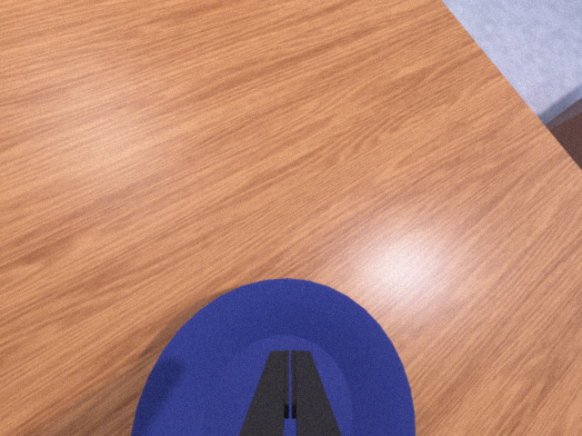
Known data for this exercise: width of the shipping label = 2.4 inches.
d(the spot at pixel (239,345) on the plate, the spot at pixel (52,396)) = 4.3 inches
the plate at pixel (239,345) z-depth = 7.8 inches
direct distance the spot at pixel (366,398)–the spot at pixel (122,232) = 7.9 inches
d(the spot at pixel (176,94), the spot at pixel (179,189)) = 3.3 inches
